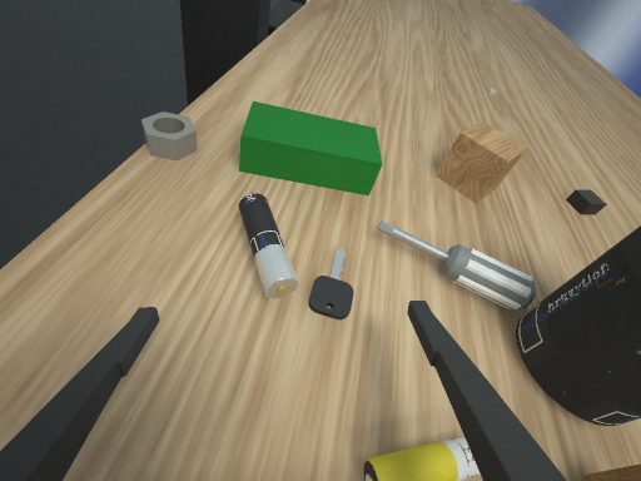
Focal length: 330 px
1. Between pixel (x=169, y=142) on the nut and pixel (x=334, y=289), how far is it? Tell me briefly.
Roughly 150 mm.
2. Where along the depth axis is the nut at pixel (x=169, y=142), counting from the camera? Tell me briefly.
Around 224 mm.
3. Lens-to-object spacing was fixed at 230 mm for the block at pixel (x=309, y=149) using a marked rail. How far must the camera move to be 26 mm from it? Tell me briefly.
It works out to 204 mm.
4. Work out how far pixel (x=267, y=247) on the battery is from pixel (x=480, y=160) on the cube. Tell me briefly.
192 mm
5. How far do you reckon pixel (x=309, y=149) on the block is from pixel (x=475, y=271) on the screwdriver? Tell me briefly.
It comes to 133 mm.
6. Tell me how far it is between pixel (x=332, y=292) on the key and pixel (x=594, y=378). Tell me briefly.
I get 128 mm.
